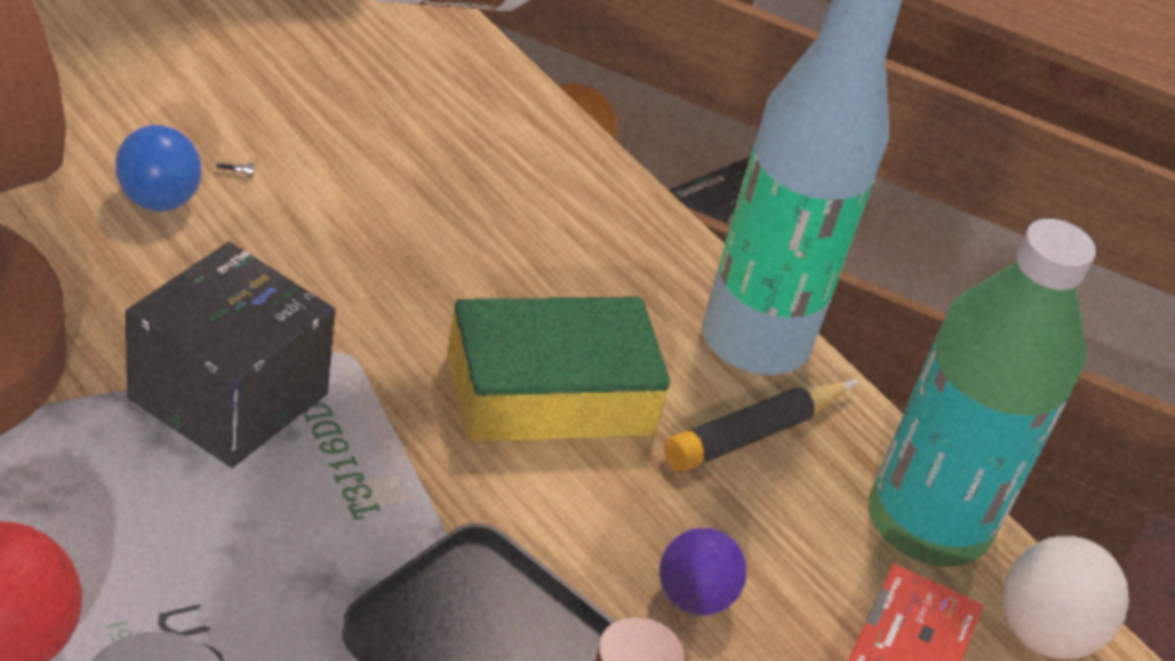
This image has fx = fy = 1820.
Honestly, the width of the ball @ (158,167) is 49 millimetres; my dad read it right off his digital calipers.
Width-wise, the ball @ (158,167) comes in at 49 millimetres.
